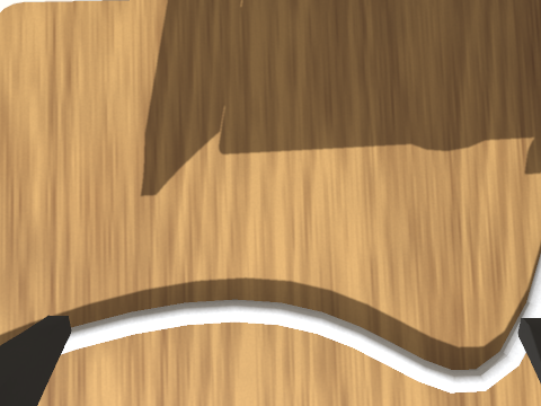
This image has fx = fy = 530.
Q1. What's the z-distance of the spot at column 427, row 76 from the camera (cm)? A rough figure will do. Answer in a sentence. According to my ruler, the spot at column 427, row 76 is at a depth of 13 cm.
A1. Along the camera's viewing axis, the spot at column 427, row 76 is 13 cm out.

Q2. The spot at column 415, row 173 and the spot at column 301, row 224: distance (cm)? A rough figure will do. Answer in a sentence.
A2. In the real scene, the spot at column 415, row 173 and the spot at column 301, row 224 are separated by 3 cm, point to point.

